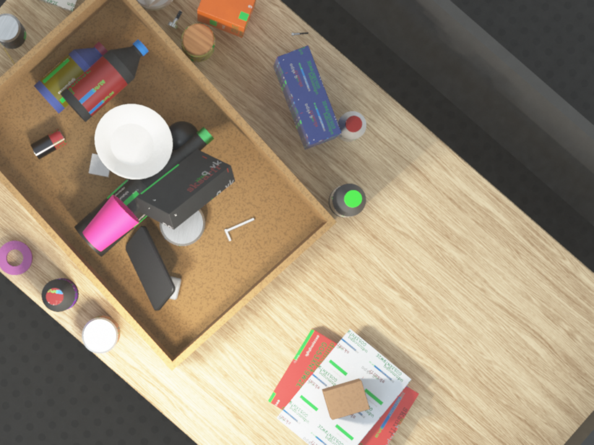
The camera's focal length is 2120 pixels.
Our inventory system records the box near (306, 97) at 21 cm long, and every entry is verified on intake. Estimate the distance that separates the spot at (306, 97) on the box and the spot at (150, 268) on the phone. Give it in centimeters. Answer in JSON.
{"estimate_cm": 53}
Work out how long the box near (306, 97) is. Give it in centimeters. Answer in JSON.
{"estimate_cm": 21}
